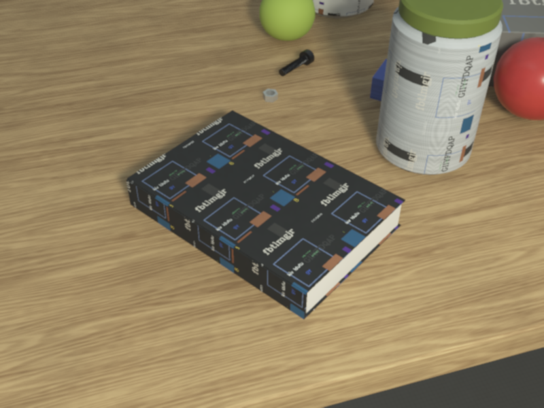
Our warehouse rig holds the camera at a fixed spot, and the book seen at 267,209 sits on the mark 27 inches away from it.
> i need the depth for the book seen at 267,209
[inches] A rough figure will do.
That's 27 inches.
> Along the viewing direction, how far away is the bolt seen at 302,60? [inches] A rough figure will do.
It's 37 inches away.
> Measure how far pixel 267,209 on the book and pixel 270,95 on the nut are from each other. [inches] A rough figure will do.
I get 9 inches.
